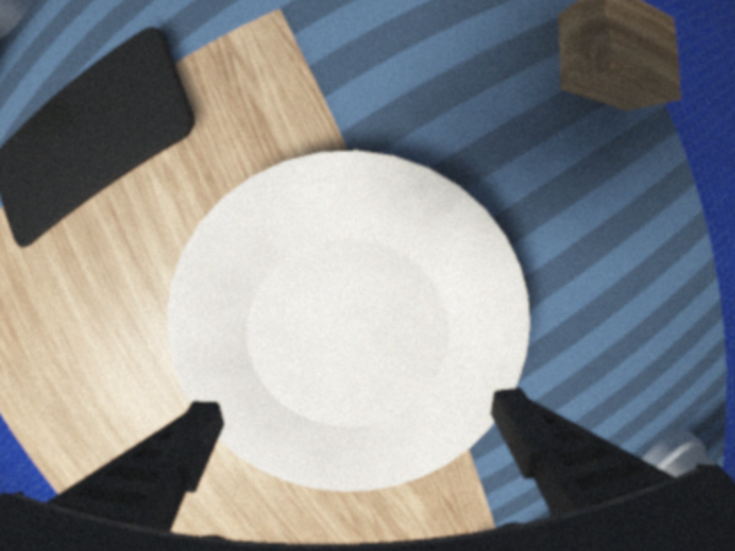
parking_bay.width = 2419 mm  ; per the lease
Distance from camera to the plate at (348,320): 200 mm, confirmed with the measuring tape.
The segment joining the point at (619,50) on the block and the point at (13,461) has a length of 2355 mm.
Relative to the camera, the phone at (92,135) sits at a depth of 166 mm.
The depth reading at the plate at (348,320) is 200 mm.
